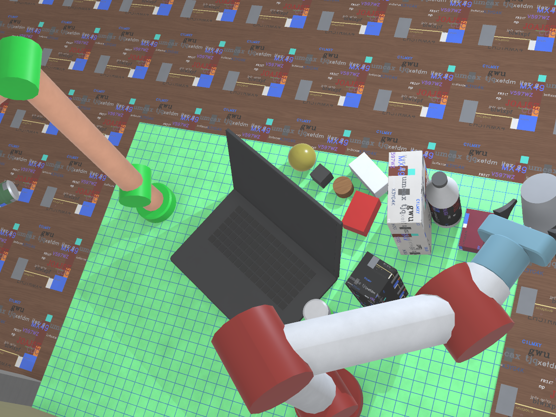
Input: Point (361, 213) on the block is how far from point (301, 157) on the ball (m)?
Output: 0.19m.
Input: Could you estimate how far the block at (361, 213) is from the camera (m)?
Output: 1.61m.
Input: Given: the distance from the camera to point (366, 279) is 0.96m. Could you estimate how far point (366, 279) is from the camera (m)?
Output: 0.96m.
